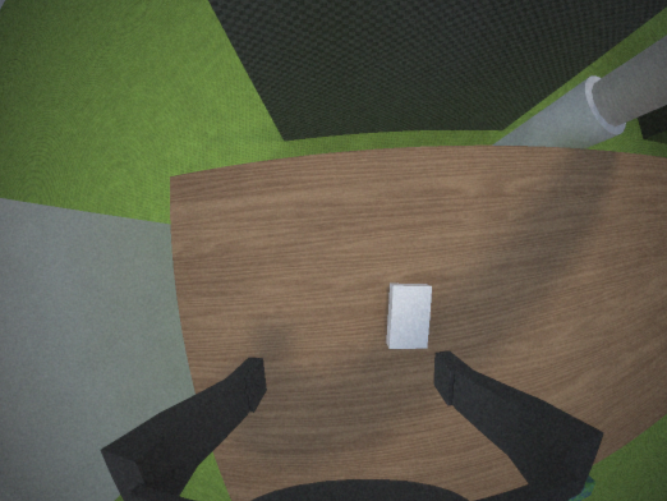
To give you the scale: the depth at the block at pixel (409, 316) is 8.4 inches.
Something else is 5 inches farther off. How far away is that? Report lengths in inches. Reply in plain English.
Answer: That comes to 13.4 inches.
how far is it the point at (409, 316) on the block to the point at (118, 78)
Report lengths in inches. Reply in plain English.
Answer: As the crow flies, the point at (409, 316) on the block to the point at (118, 78) is 57.3 inches.
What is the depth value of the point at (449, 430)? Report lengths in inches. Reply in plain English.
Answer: Along the camera's viewing axis, the point at (449, 430) is 9 inches out.
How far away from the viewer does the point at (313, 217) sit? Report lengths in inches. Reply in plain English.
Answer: The point at (313, 217) has a depth from the camera of 9.1 inches.
